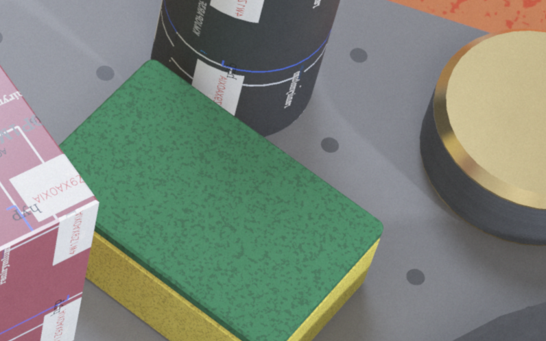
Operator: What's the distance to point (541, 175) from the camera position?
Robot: Depth: 37 in.
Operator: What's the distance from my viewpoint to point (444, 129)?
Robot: 37 in, roughly.
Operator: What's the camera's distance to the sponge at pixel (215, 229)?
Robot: Close to 35 in.
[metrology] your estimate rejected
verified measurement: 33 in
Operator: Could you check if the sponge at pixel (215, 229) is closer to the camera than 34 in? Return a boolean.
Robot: True
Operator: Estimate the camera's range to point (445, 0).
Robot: That's 67 in.
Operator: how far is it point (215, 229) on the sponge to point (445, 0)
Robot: It comes to 35 in.
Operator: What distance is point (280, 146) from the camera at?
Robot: That's 36 in.
